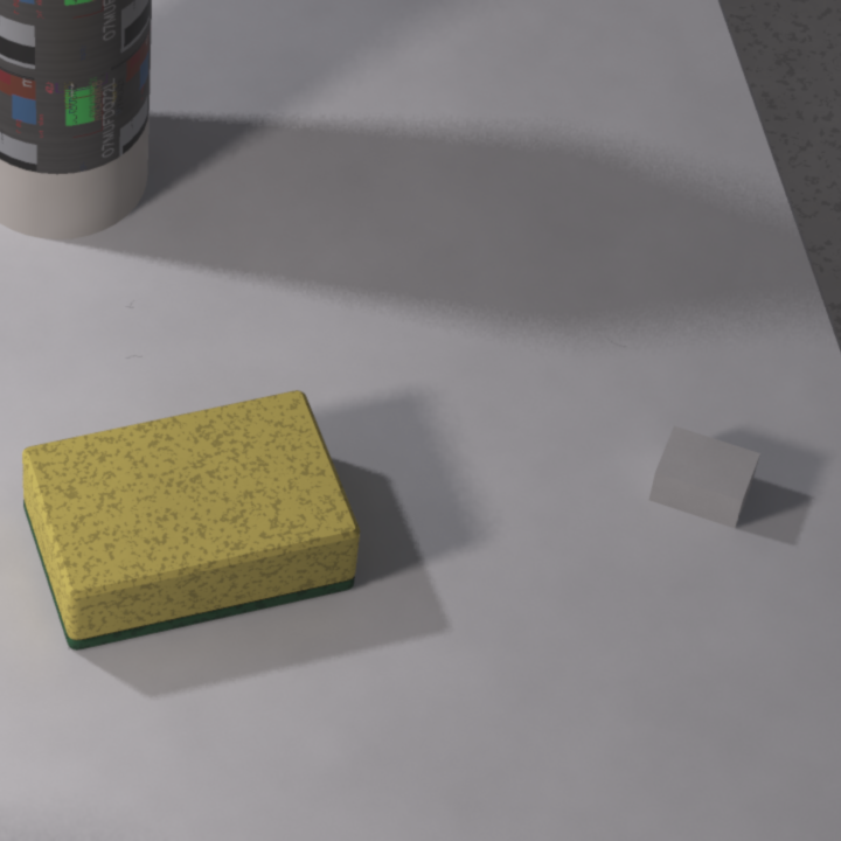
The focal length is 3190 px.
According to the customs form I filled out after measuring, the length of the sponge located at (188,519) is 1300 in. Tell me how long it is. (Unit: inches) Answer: I think there's been a mix-up: it looks like 4.6 in, not 1300 in.
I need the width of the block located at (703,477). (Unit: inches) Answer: approximately 1.4 in
